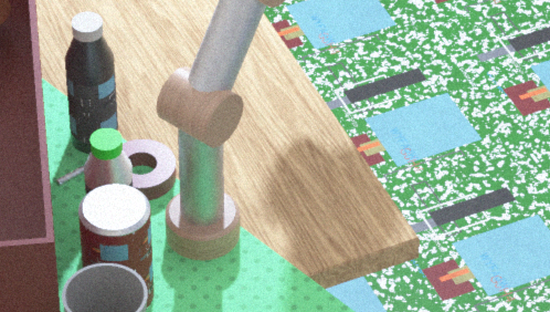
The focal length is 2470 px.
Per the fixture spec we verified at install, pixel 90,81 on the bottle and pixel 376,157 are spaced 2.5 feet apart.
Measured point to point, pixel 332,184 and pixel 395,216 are 0.2 feet apart.
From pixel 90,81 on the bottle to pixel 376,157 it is 2.5 feet.
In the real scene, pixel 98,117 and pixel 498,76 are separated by 2.8 feet, point to point.
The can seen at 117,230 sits 5.4 feet from the camera.
